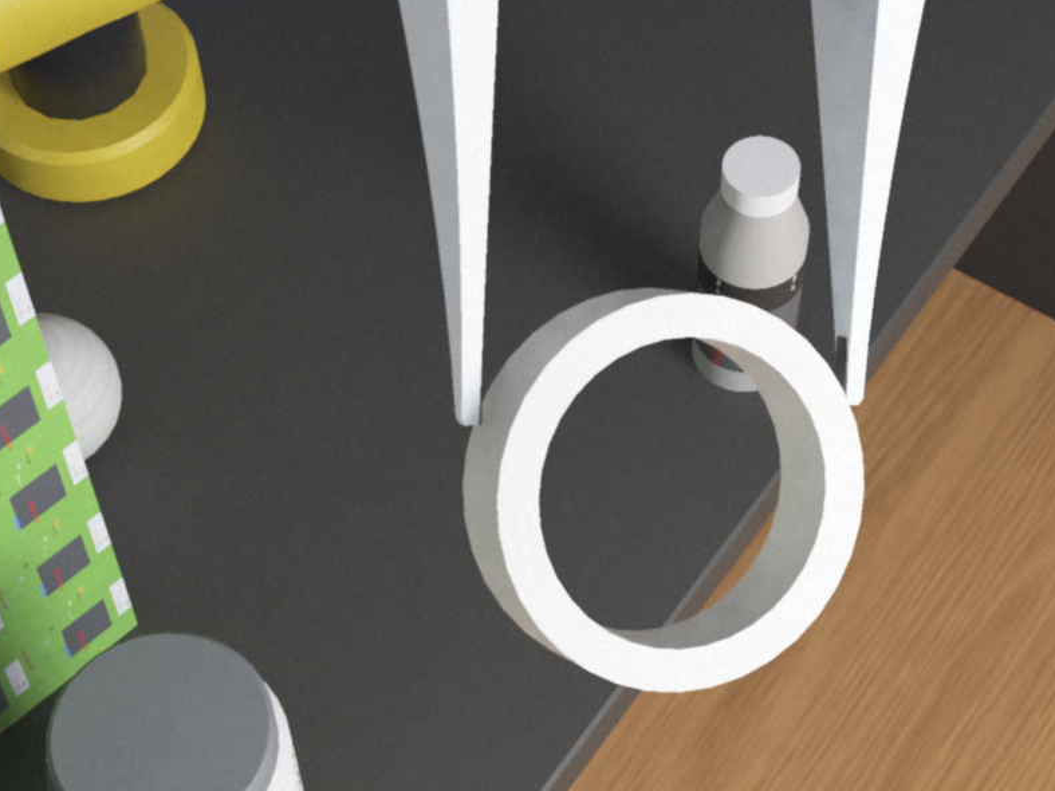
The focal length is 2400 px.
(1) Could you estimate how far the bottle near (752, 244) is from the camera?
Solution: 94.7 cm
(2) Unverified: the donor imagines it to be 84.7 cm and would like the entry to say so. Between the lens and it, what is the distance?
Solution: 94.7 cm
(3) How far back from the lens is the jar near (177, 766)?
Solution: 78.7 cm
